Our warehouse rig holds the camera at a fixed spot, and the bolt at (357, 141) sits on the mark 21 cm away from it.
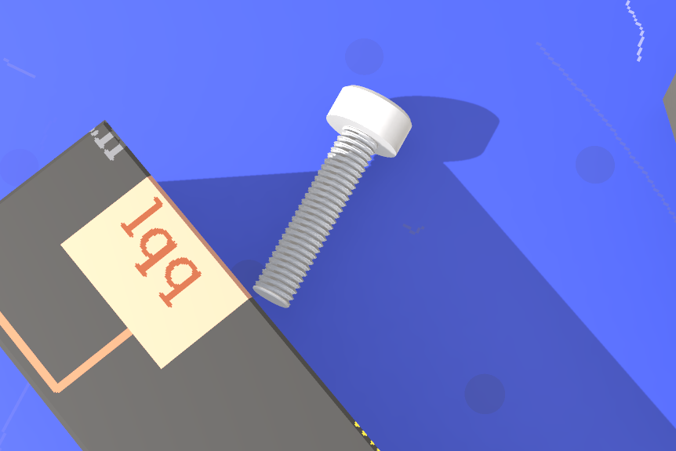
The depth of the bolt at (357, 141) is 21 cm.
